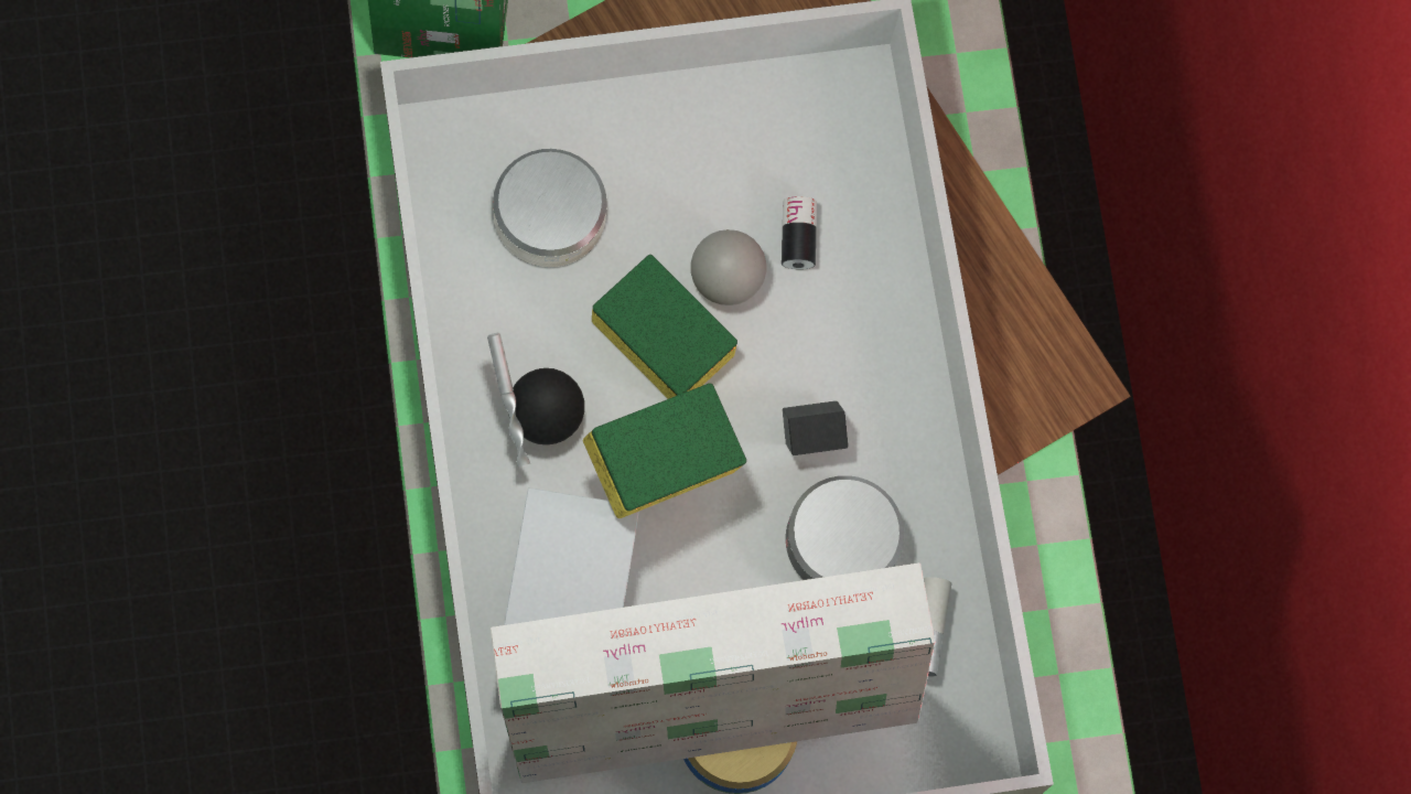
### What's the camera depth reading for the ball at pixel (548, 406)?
2.29 metres

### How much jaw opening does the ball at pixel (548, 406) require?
0.05 metres

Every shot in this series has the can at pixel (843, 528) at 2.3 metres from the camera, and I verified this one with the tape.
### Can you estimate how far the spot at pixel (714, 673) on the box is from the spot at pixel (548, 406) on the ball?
0.32 metres

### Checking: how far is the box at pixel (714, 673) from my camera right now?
2.05 metres

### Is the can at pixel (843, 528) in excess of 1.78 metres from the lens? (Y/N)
Y

